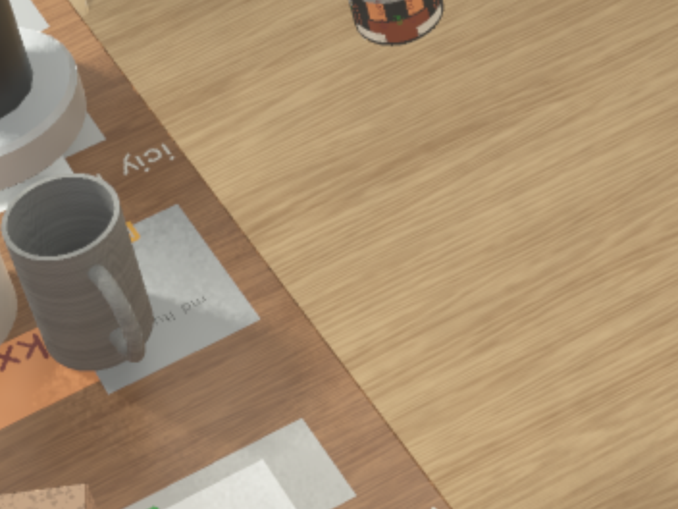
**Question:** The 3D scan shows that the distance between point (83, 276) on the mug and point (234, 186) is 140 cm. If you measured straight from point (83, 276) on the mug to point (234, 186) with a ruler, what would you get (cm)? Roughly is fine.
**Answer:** 140

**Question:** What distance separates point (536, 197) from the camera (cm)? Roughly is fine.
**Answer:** 218

